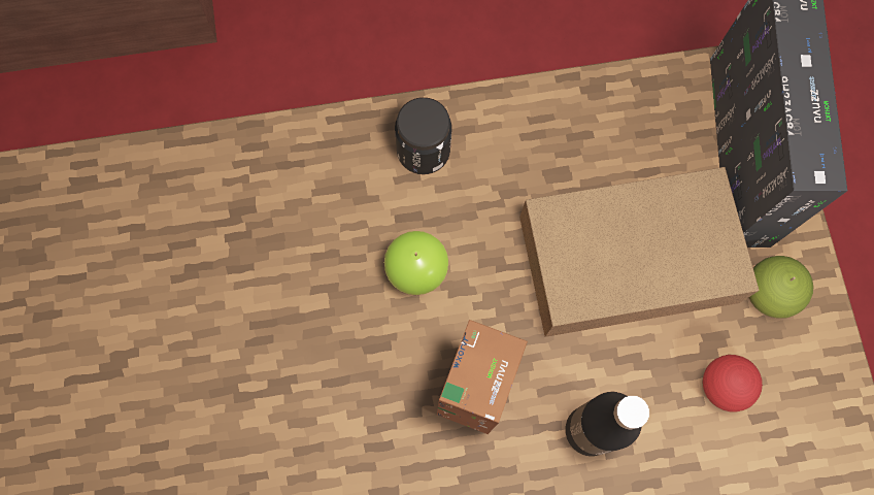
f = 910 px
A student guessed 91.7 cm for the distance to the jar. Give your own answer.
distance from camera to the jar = 108.2 cm
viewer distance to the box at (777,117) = 98.4 cm
